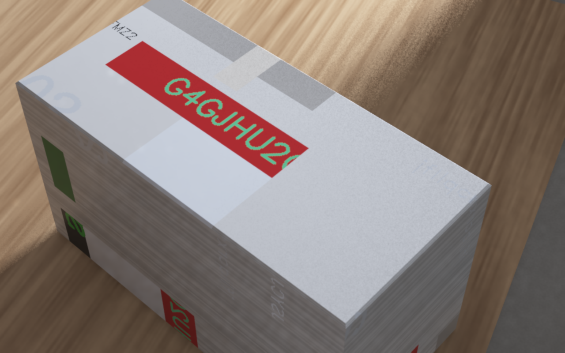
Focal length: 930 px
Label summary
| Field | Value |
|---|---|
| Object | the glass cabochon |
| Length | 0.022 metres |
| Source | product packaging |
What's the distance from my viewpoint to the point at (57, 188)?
Estimated at 0.315 metres.
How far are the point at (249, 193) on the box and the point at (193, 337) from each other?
The distance is about 0.071 metres.
